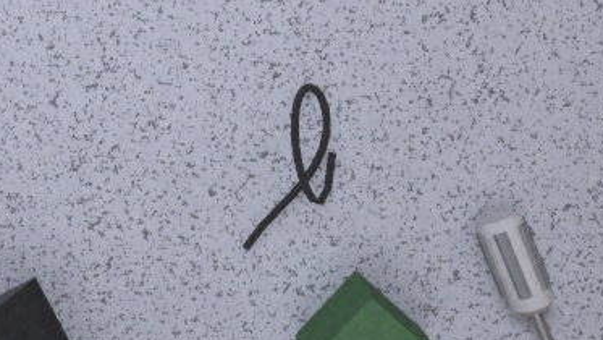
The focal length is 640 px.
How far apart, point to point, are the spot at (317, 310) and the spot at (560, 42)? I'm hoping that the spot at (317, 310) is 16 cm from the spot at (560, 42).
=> 18.9 cm.
